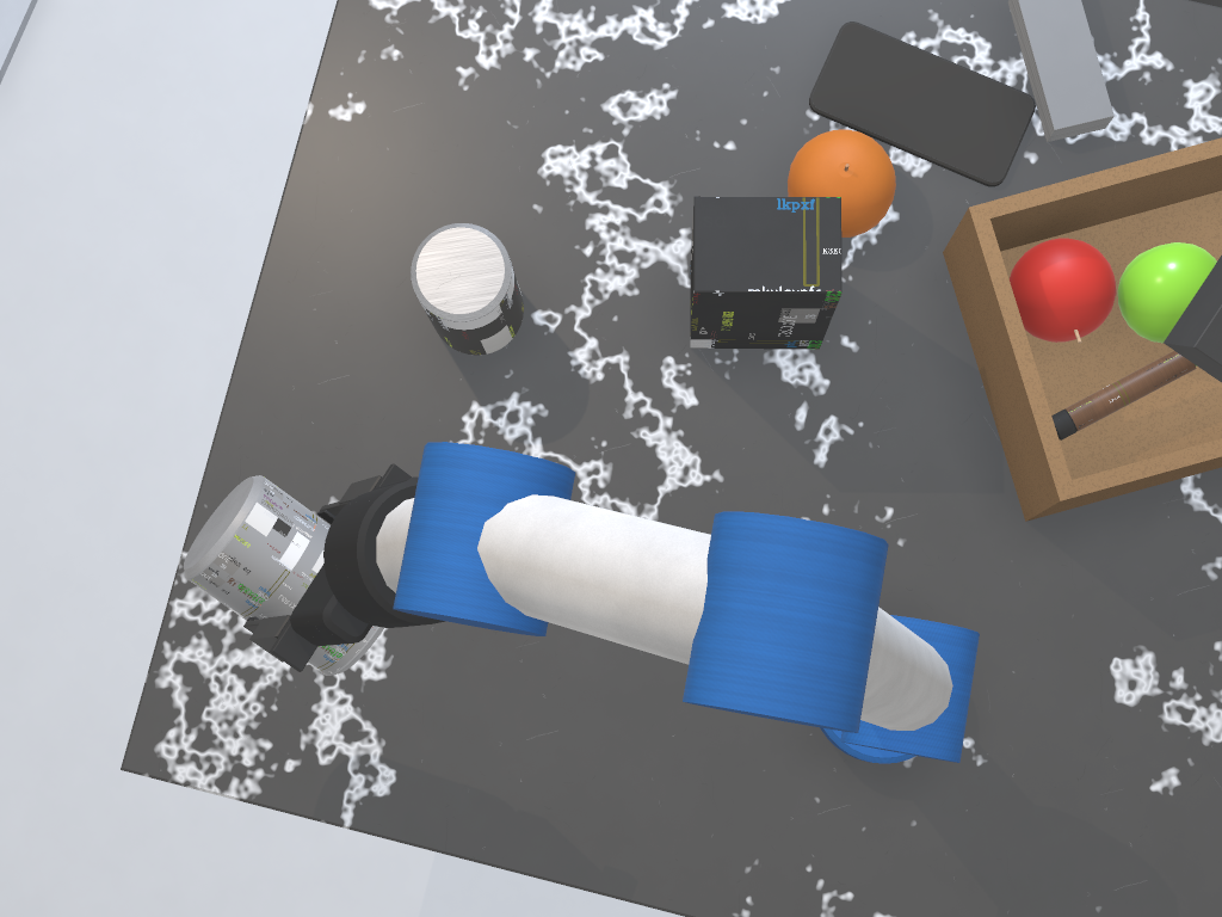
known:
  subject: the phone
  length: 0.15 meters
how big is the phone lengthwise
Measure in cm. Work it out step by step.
True span = 15.0 cm (given)
There's nothing to calculate: the length is 15.0 cm.
